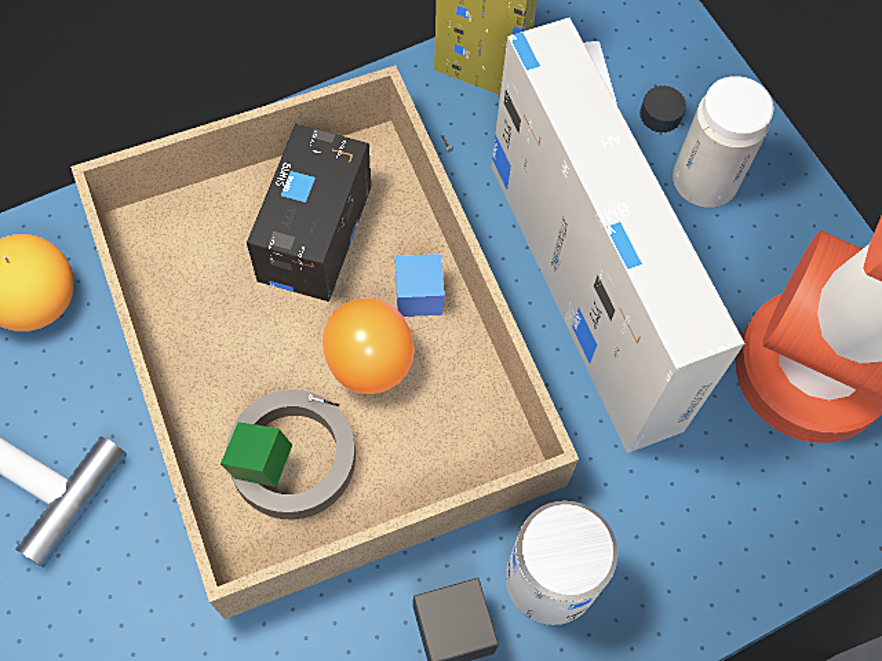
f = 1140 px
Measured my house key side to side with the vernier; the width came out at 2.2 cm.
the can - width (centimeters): 7
